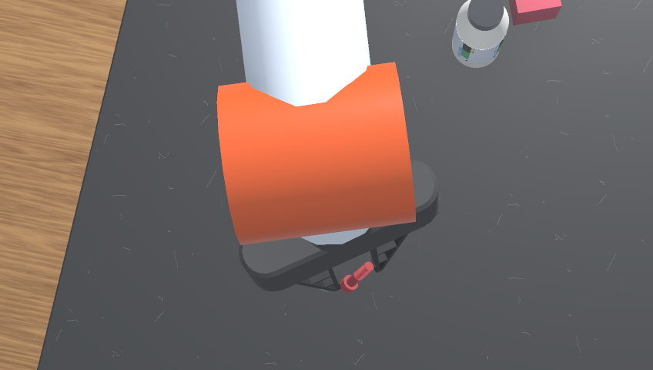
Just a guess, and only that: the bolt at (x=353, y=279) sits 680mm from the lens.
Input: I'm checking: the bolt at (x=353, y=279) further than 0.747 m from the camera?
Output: Yep
